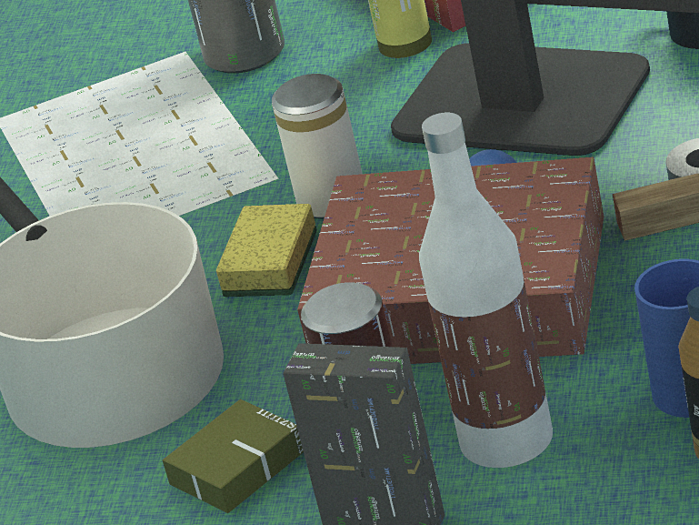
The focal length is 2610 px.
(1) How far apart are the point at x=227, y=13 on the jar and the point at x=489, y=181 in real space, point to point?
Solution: approx 0.45 m
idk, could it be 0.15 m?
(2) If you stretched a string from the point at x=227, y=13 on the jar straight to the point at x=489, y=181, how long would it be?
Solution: Looks like 0.45 m.
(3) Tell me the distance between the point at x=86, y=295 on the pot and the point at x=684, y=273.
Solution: About 0.57 m apart.
